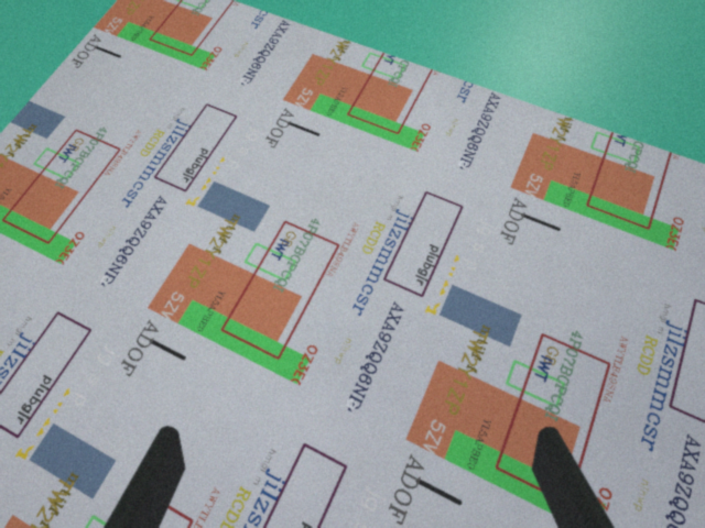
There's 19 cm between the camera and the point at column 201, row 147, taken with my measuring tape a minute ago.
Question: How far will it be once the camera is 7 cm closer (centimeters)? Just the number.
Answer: 12

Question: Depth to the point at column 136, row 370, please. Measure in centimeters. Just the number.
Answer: 15.9

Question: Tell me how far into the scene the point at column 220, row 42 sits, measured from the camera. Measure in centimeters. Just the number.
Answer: 21

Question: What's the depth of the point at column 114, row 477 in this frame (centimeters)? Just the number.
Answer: 14.7

